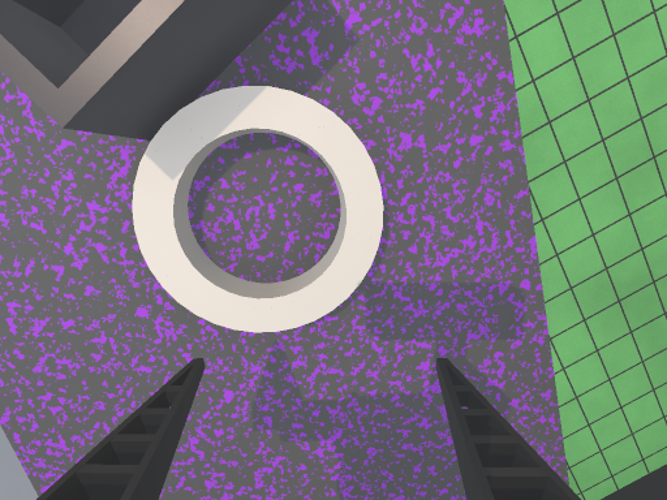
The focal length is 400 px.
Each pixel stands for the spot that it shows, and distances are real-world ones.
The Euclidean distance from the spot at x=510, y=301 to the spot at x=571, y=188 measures 0.07 metres.
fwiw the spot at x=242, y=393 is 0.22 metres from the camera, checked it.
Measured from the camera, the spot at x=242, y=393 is 0.22 metres away.
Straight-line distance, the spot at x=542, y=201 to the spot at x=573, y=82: 0.06 metres.
